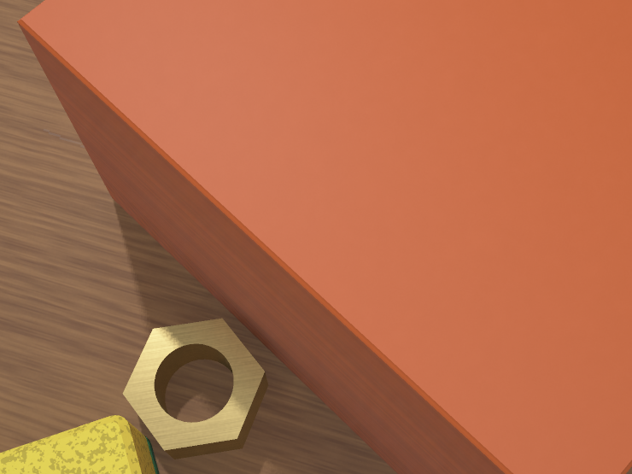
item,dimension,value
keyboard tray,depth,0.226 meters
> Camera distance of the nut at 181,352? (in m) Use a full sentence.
In camera coordinates, the nut at 181,352 has a depth of 0.238 meters.
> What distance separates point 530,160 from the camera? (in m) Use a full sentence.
Measured from the camera, point 530,160 is 0.171 meters away.
